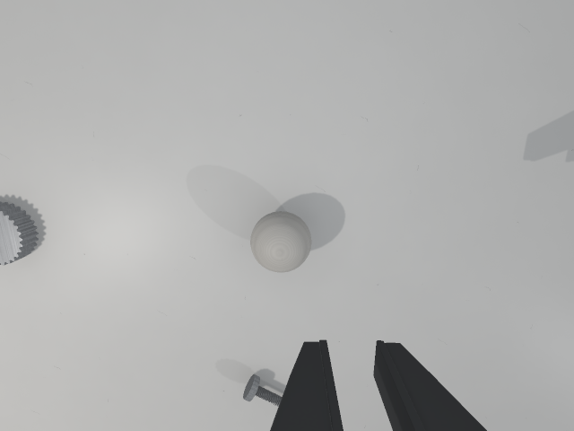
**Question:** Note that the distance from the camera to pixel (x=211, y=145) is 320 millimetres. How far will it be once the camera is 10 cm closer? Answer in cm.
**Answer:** 22 cm

